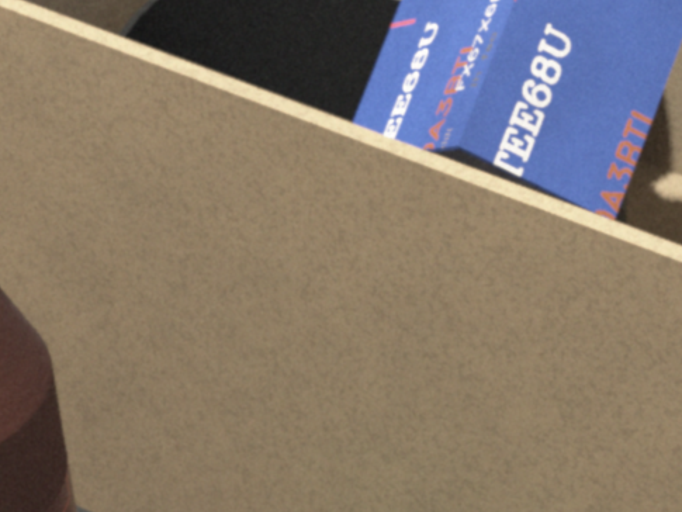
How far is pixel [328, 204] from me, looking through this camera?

approx. 84.7 cm

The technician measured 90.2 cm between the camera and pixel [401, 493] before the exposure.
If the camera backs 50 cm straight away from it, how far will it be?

140.2 cm

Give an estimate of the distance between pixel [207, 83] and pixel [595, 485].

approx. 17.2 cm

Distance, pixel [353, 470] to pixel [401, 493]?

approx. 1.9 cm

